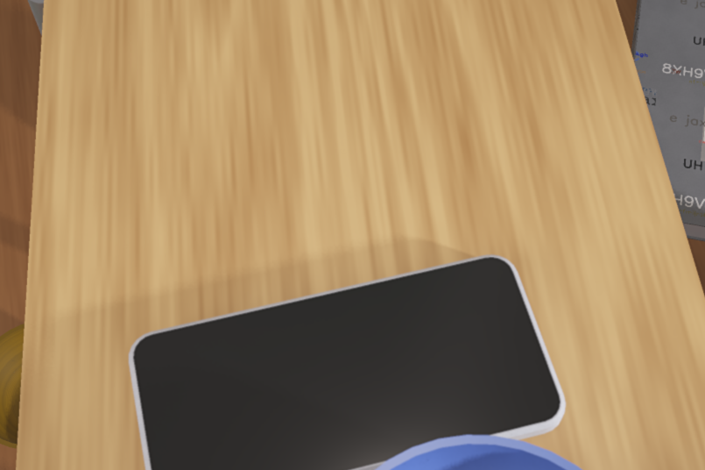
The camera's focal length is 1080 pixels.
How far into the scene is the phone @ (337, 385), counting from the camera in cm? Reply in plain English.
In camera coordinates, the phone @ (337, 385) has a depth of 38.6 centimetres.
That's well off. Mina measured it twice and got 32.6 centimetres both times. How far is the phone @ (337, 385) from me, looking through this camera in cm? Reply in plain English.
The camera sees the phone @ (337, 385) at a depth of 32.6 centimetres.
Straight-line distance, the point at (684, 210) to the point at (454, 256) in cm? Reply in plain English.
Going straight from the point at (684, 210) to the point at (454, 256) covers 33.8 centimetres.
